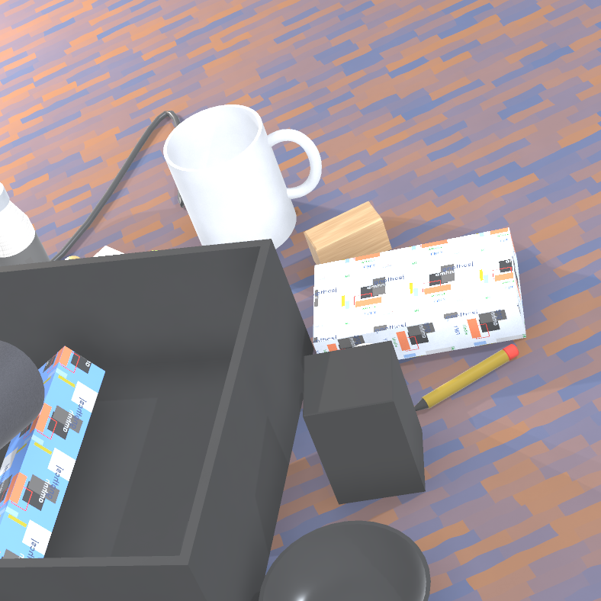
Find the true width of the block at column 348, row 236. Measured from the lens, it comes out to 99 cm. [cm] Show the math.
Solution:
Distance from the camera ≈ 99.0 cm, as given
Edge pixels: (339, 215), (354, 257)
Size in the image = sqrt((354 - 339)^2 + (257 - 215)^2) = 45 px
Focal length ≈ 1580 px
Real size = distance from the camera * size in the image / focal length = 99.0 * 45 / 1580 = 2.8 cm
